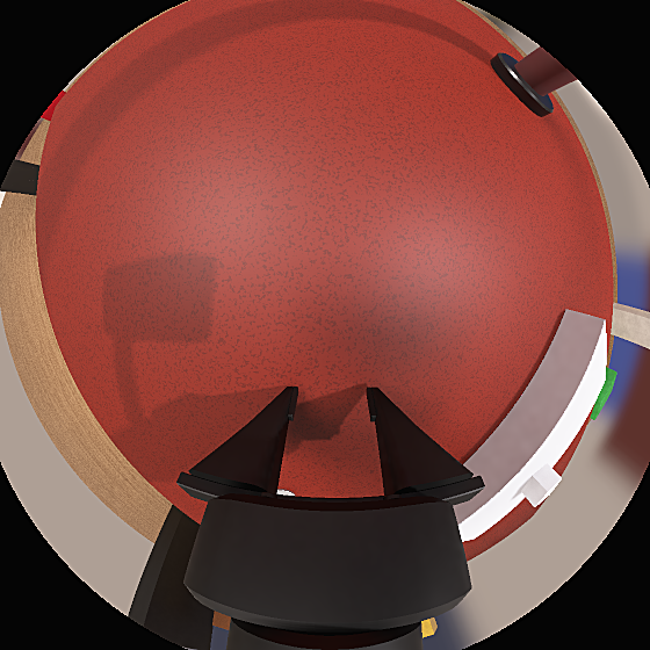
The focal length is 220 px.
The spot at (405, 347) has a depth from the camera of 114 millimeters.
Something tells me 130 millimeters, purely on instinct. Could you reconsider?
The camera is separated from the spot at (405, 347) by 114 millimeters.
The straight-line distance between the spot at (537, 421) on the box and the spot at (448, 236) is 166 millimeters.
